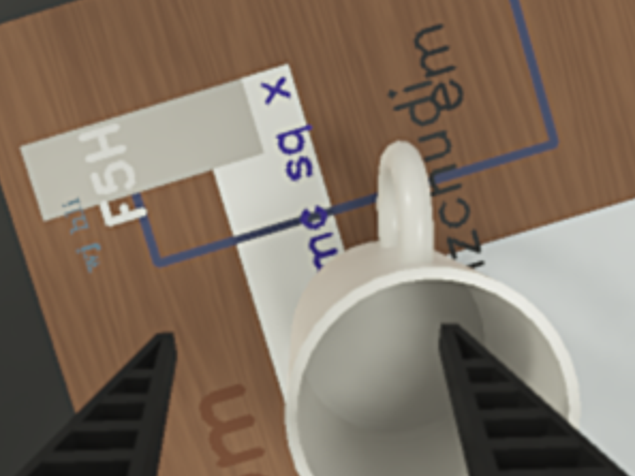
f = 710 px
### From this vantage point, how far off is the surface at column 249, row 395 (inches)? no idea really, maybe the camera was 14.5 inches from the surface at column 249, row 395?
11.4 inches

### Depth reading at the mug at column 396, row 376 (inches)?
11.3 inches

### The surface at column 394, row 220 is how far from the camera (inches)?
10.2 inches

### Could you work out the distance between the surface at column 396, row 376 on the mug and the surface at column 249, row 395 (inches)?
2.4 inches

